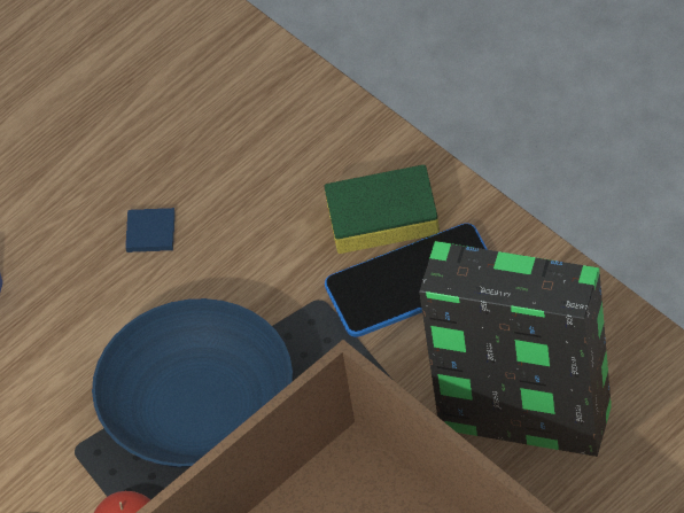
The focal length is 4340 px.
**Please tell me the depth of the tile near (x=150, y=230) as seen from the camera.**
It's about 4.2 meters away.

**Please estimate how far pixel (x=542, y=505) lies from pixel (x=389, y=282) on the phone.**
About 0.4 meters.

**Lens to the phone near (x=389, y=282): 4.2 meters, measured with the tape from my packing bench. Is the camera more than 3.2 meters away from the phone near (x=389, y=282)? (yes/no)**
Yes

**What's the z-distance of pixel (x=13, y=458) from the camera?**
The camera is 4.1 meters from pixel (x=13, y=458).

